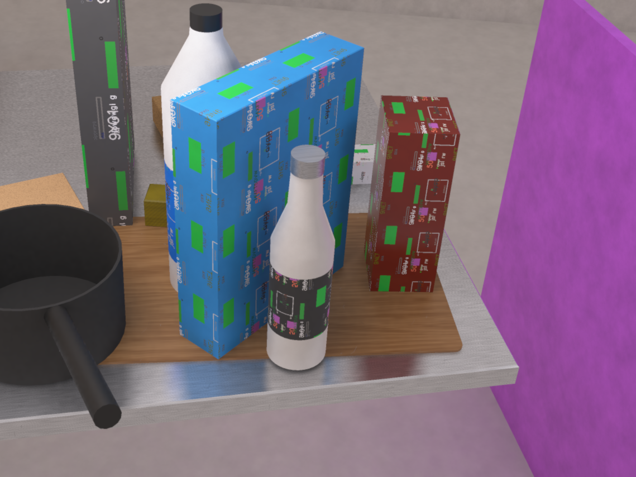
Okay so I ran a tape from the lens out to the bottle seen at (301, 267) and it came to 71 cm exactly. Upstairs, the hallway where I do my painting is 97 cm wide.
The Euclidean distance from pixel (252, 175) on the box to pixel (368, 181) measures 34 cm.
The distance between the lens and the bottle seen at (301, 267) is 71 cm.
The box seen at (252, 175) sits 71 cm from the camera.
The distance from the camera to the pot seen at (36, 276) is 85 cm.
